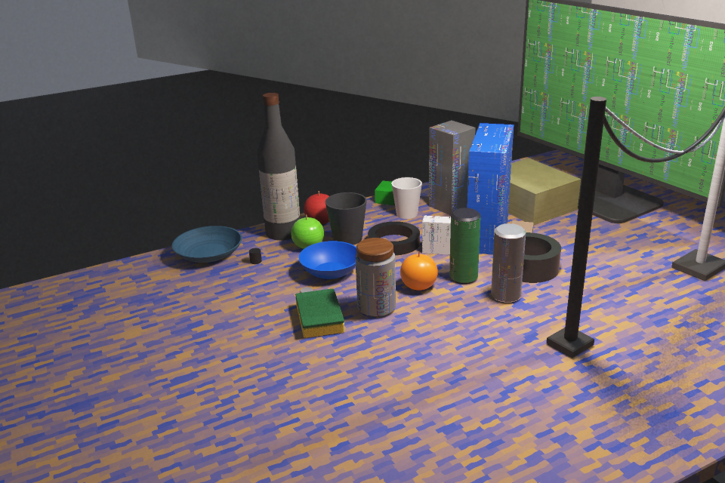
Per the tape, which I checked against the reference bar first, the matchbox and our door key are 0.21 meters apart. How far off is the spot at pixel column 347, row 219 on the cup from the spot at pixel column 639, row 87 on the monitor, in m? 0.66 meters
